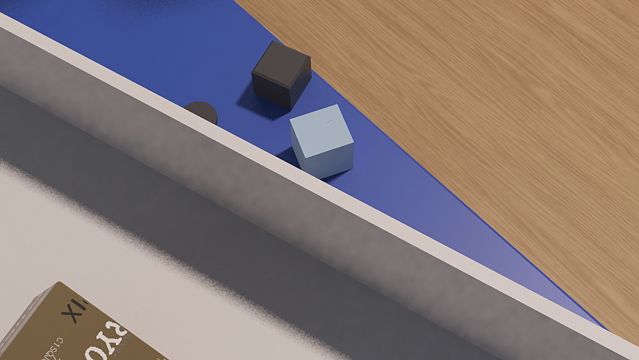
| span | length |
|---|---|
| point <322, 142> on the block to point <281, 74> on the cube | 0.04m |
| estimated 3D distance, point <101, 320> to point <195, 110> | 0.145m |
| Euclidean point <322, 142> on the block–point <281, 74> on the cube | 0.04m |
